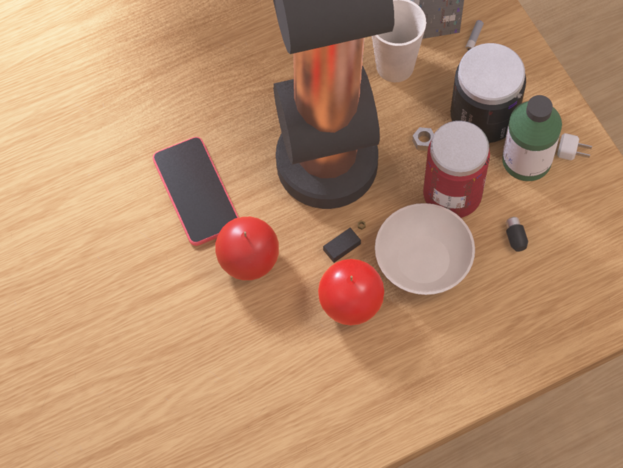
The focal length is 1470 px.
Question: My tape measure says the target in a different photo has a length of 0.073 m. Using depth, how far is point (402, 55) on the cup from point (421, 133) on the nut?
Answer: 0.11 m

